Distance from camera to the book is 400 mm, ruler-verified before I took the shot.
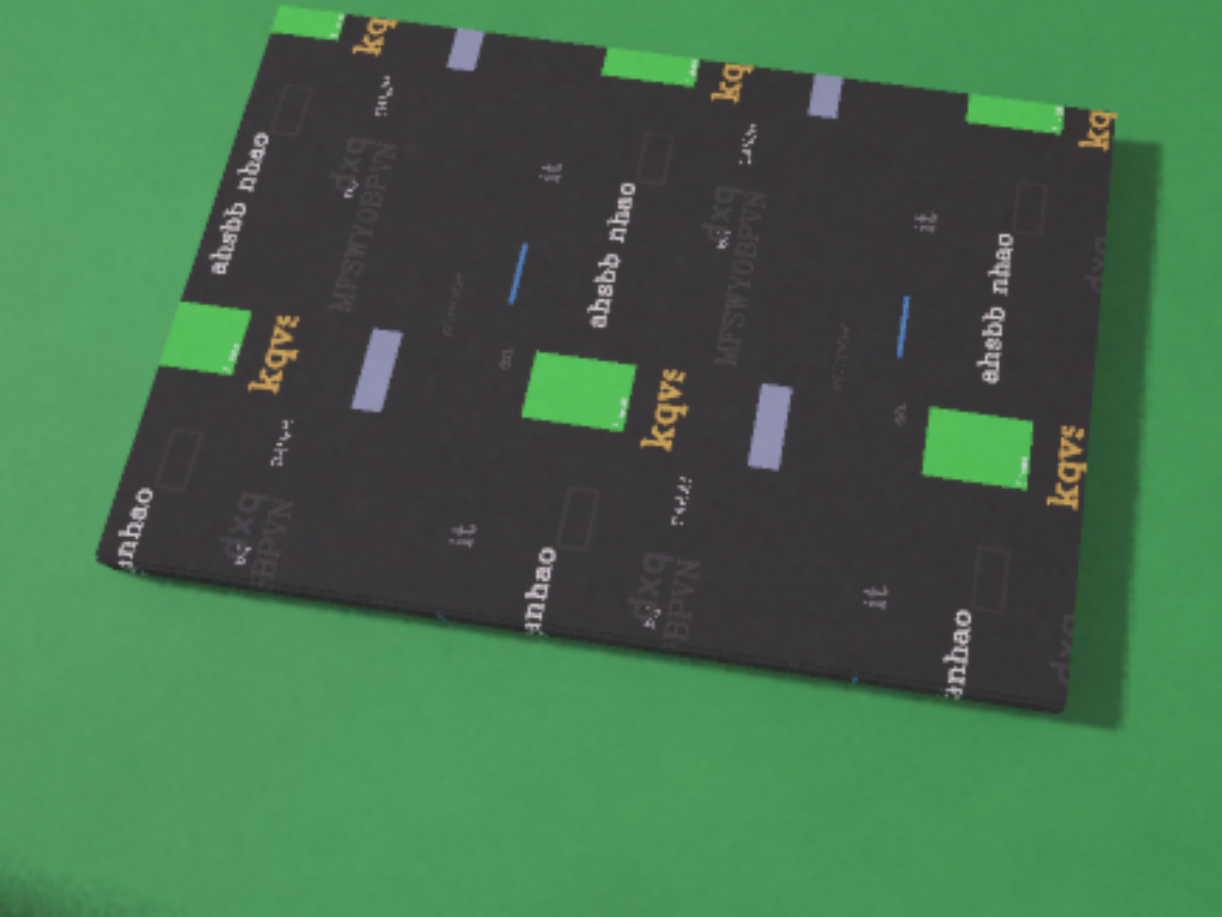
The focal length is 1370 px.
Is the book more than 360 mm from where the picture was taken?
yes
